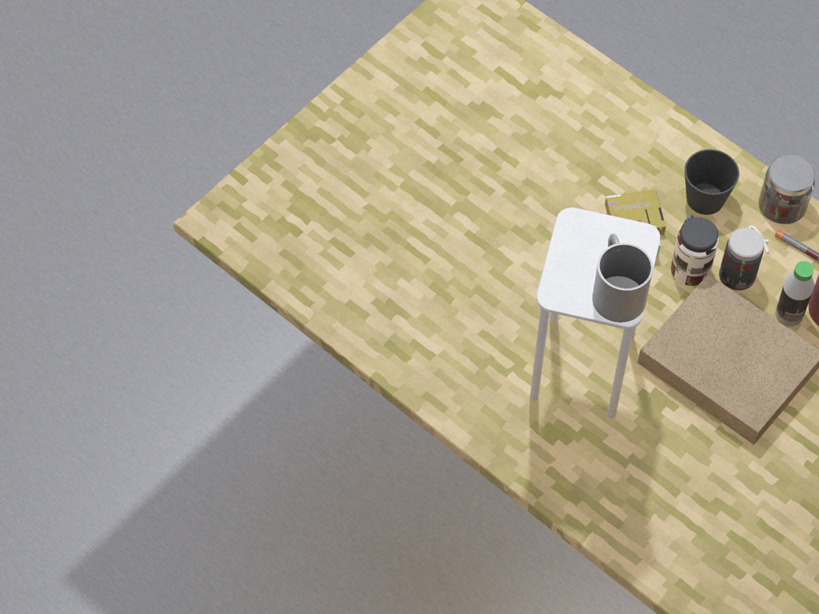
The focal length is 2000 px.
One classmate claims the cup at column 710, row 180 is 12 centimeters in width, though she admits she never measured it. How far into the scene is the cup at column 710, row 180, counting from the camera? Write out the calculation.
Real size ~ 8.9 cm
Endpoints: (685, 182), (737, 182)
Size in pixels = 737 - 685 = 52 px
Distance from the camera = focal length * real size / size in pixels = 2000 * 8.9 / 52 = 342.3 cm
